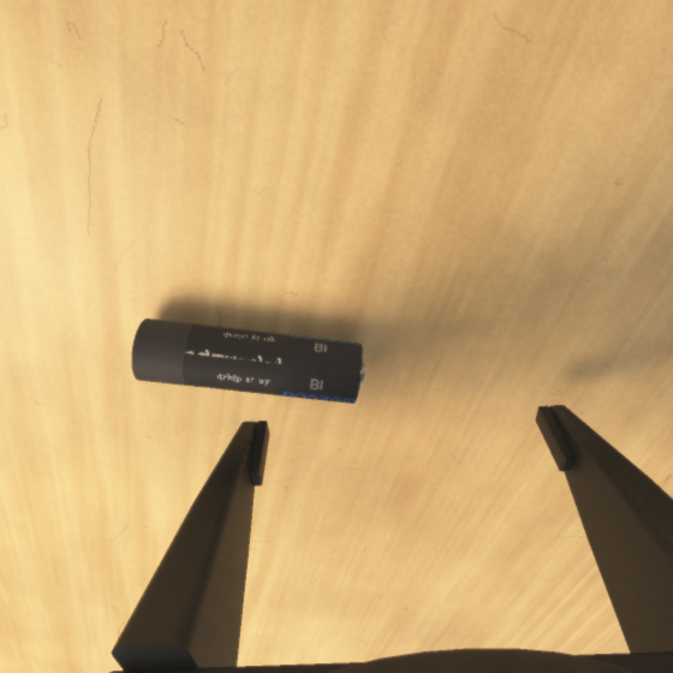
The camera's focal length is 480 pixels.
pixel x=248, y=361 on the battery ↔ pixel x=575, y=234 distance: 7.4 cm
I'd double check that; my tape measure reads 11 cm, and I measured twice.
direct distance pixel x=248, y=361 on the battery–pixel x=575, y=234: 11 cm
